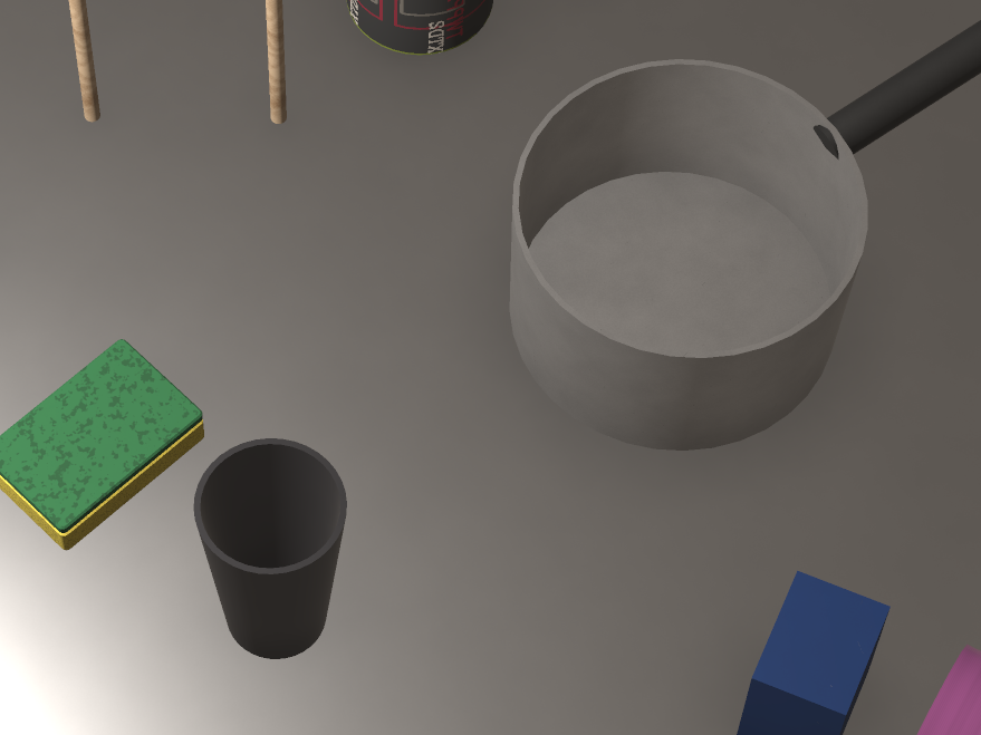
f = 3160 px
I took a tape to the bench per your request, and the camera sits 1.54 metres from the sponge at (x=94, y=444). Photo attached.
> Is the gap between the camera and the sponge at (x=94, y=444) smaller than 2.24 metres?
Yes.
